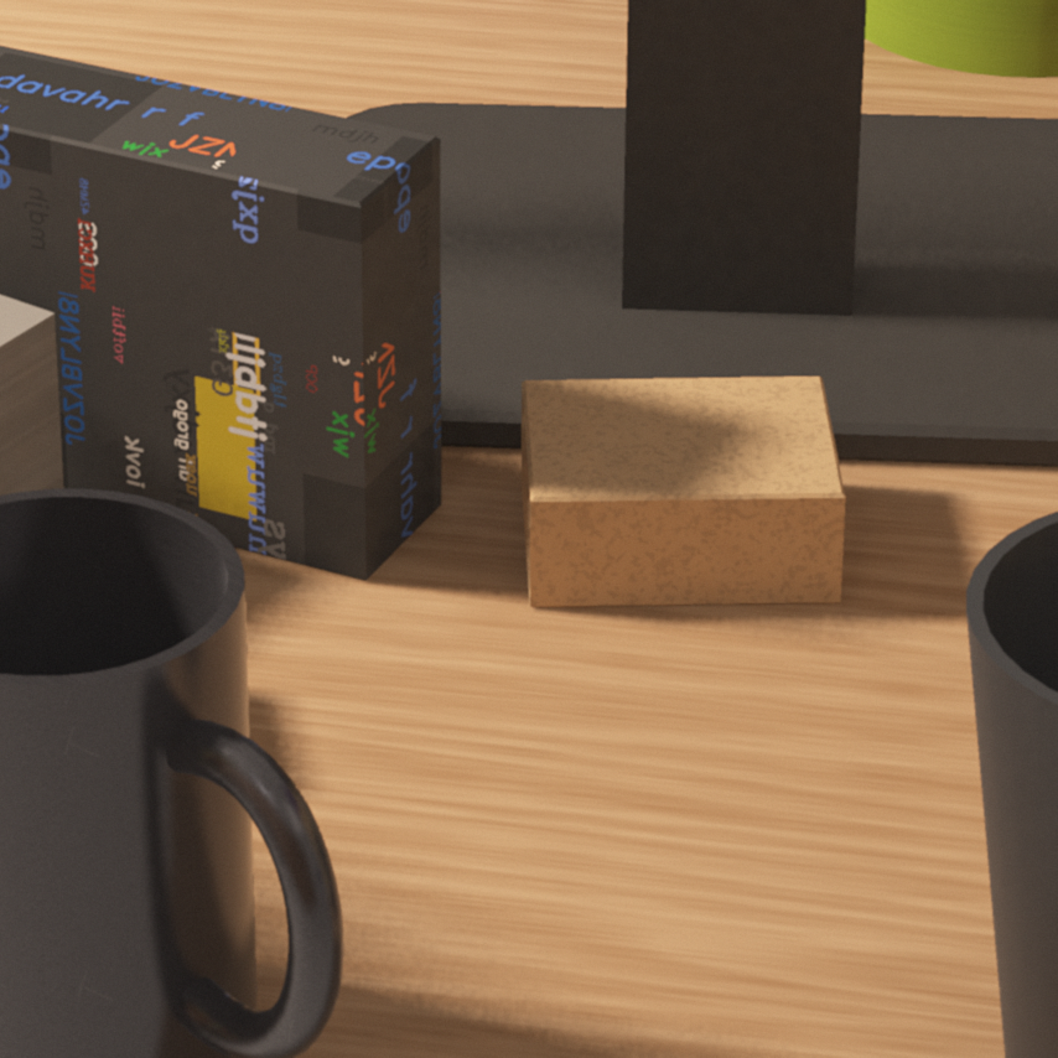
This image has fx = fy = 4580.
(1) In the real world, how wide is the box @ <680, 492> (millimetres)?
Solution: 69 millimetres
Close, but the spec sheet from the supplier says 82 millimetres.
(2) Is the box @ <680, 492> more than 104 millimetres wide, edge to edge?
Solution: no
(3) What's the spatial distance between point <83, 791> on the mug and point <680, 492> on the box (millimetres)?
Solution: 269 millimetres
